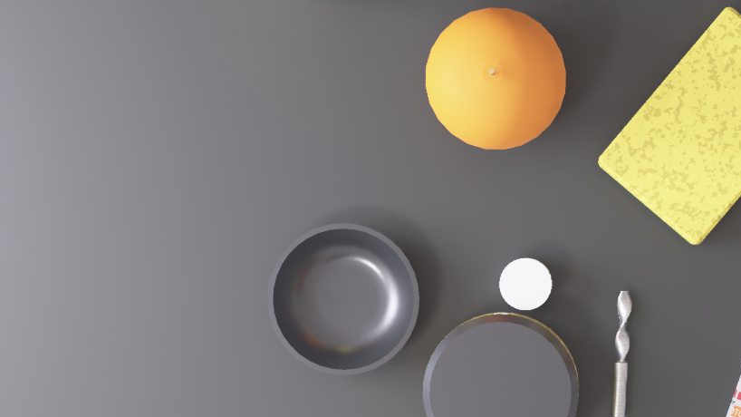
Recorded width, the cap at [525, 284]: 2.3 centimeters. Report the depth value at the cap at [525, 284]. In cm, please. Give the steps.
Actual span ≈ 2.3 cm, as given
Edge pixels: (500, 284), (551, 284)
Apparent span = 551 - 500 = 51 px
Focal length ≈ 1830 px
Distance = focal length × actual span / apparent span = 1830 × 2.3 / 51 = 82.5 cm
